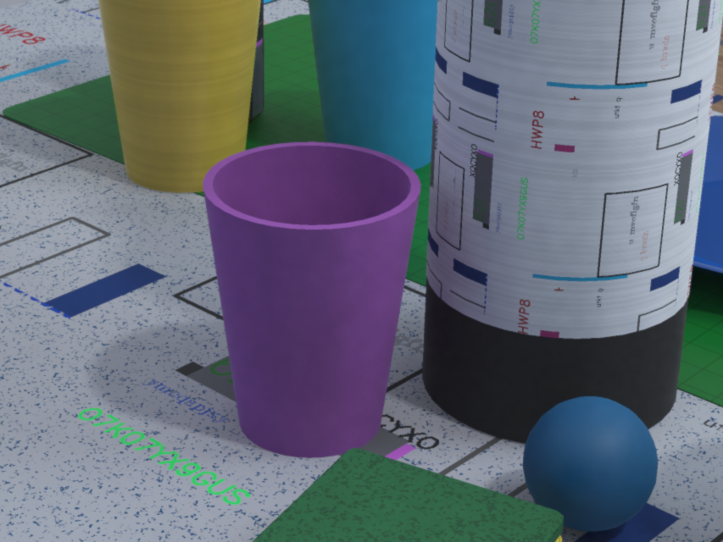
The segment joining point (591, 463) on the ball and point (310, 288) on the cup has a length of 0.097 metres.
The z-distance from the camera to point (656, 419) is 0.553 metres.
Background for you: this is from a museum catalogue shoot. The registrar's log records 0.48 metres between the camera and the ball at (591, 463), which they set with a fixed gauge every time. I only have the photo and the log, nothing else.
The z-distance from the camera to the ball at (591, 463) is 0.48 metres.
